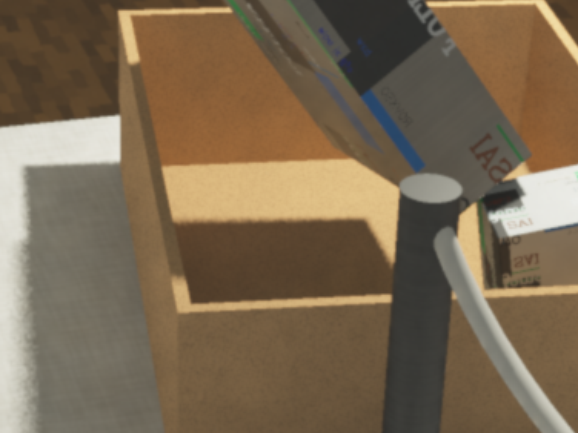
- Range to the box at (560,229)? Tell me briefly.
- The camera is 1.018 m from the box at (560,229).
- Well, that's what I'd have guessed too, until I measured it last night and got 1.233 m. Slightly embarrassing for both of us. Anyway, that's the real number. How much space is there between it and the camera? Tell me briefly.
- It's 1.233 m away.
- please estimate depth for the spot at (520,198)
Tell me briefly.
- That's 1.264 m.
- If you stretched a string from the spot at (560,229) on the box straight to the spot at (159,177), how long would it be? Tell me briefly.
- Straight line: 0.276 m.
